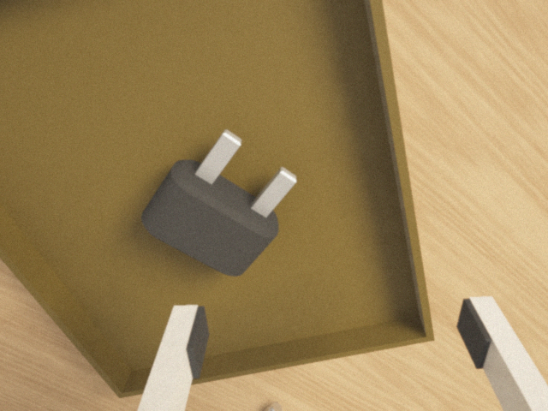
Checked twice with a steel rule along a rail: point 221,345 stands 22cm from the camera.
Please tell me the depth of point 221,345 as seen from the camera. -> 22cm
